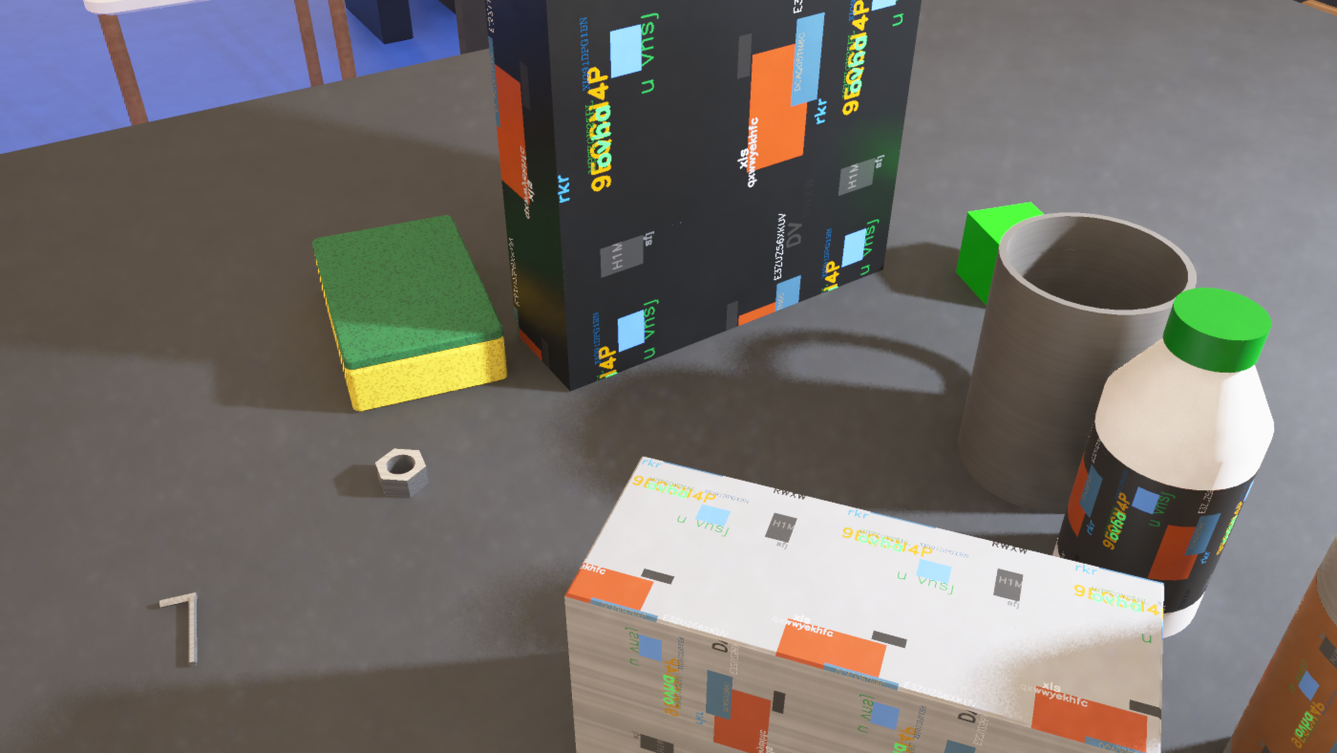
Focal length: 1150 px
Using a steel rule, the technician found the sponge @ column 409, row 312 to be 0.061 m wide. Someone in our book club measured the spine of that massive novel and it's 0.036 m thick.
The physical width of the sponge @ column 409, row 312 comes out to 0.061 m.
